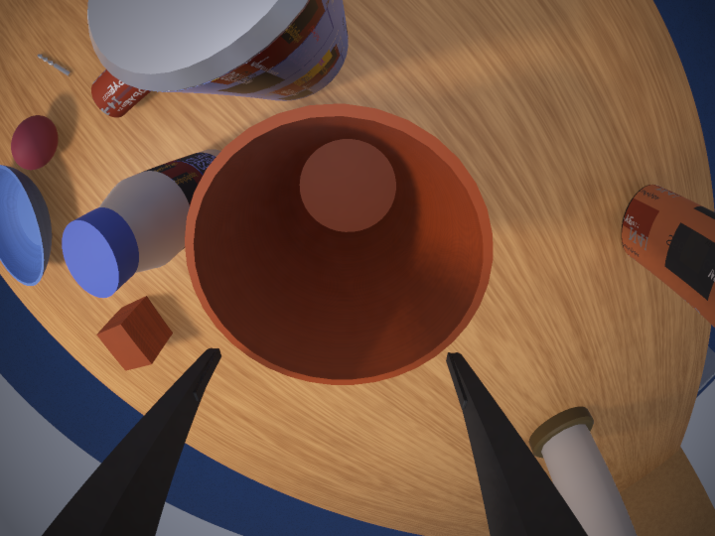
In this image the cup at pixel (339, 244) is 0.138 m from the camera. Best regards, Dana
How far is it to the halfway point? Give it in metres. 0.069
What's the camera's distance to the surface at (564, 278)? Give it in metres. 0.163
